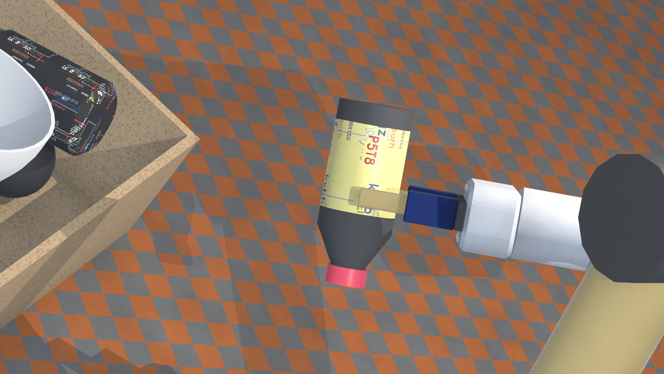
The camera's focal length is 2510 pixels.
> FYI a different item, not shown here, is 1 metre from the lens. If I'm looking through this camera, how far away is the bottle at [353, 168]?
1.81 metres or so.
